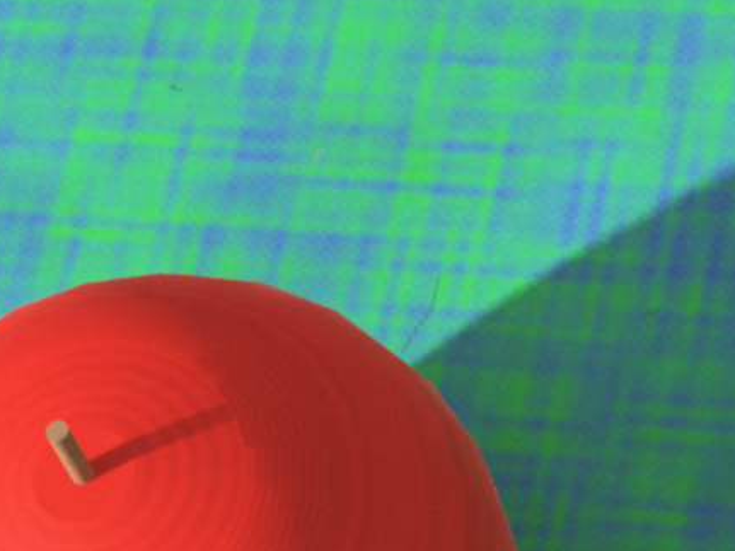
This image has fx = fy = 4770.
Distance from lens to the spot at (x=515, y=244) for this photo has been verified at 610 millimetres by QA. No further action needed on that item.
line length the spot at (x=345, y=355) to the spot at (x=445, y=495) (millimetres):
20
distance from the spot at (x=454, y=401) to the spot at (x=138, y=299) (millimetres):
74
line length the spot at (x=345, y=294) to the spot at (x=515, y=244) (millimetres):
23
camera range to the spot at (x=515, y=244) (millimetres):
610
